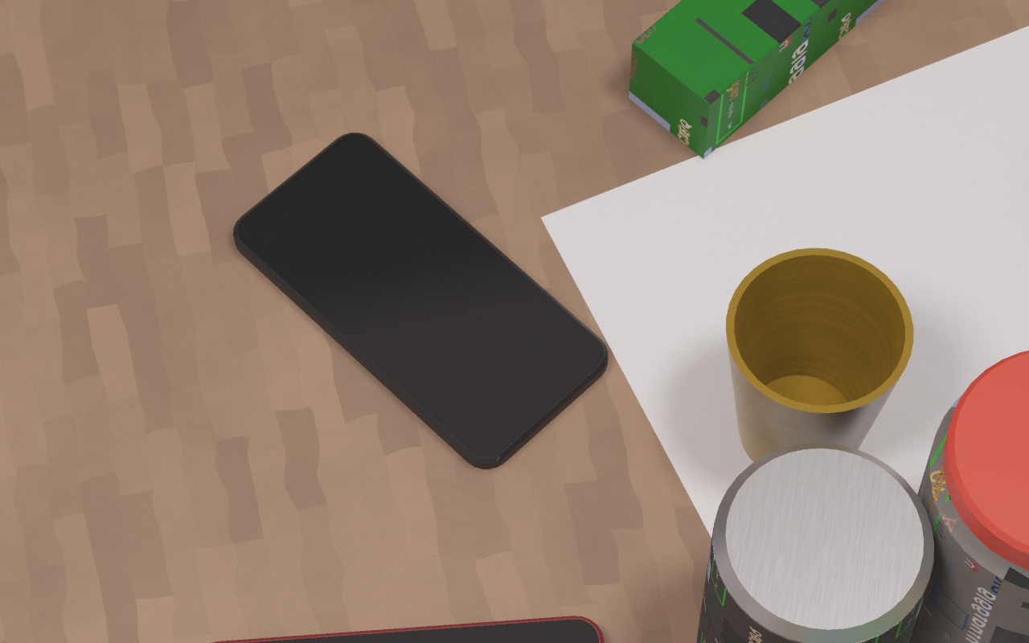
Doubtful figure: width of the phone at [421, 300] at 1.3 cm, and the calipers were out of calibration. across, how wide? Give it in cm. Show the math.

Depth ≈ 107.6 cm
Edge pixels: (359, 363), (479, 233)
Size in pixels = √((479 − 359)² + (363 − 233)²) = 177 px
Focal length ≈ 2750 px
Physical size = depth × size in pixels / focal length = 107.6 × 177 / 2750 = 6.9 cm
